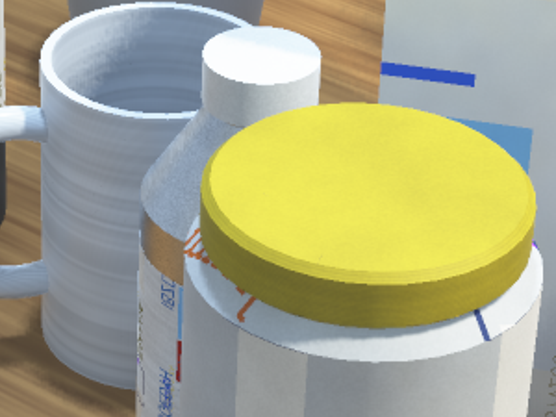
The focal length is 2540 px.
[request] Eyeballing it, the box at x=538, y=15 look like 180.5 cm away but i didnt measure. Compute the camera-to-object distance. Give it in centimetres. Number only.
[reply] 62.2
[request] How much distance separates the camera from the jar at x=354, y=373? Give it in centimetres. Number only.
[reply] 55.4
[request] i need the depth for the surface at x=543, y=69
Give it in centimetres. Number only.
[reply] 62.9
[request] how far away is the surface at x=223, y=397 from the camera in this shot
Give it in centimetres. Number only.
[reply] 57.5
